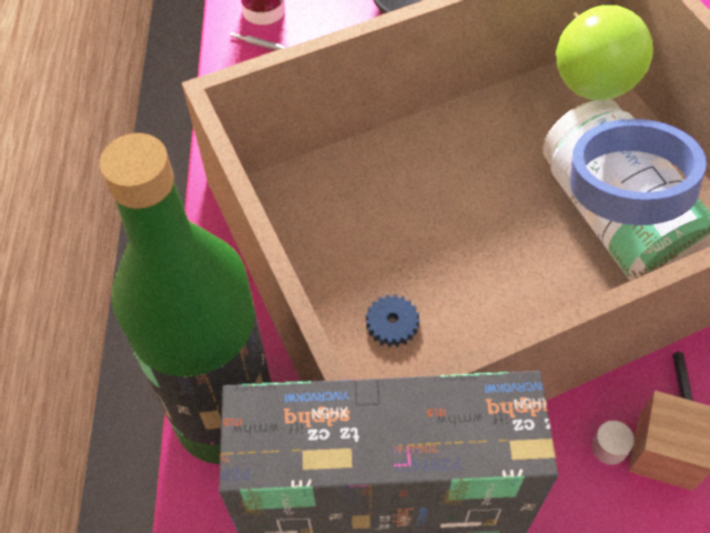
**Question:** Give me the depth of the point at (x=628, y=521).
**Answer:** 61.4 cm

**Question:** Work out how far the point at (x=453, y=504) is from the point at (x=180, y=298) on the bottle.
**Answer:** 17.8 cm

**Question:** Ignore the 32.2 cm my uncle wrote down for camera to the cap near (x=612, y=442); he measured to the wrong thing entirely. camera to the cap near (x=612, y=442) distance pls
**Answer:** 62.3 cm

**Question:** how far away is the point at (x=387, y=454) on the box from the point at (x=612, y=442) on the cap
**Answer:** 24.8 cm

